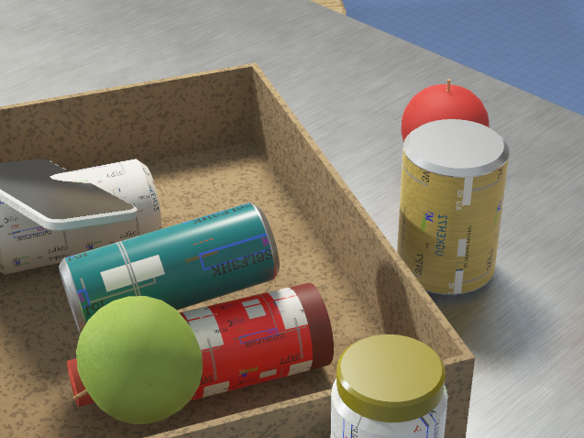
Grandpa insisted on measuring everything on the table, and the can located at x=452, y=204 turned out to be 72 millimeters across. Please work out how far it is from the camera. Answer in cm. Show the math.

Real span ≈ 7.2 cm, as given
Edges: (400, 201), (501, 212)
Span in pixels = √((501 - 400)² + (212 - 201)²) = 102 px
Focal length ≈ 1210 px
Distance from the camera = focal length × real span / span in pixels = 1210 × 7.2 / 102 = 85.4 cm
